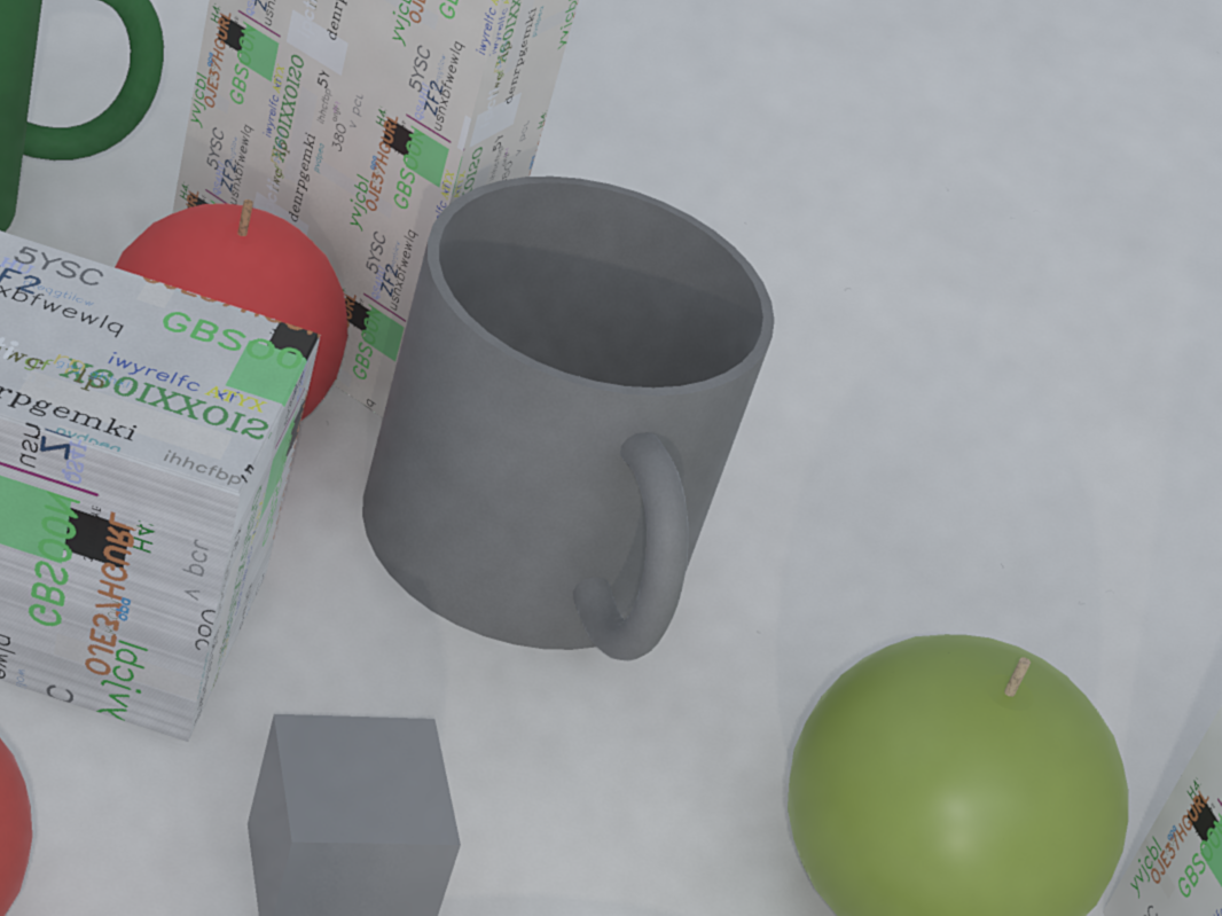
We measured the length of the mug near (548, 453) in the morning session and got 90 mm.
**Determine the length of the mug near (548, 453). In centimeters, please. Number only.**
9

